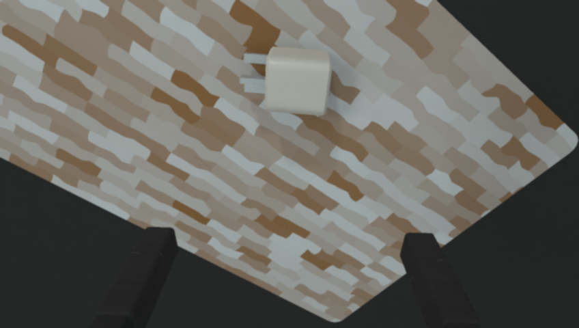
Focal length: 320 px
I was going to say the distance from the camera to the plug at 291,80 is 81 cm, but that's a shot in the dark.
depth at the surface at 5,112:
27.6 cm
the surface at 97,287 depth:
39.1 cm
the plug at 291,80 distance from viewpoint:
20.9 cm
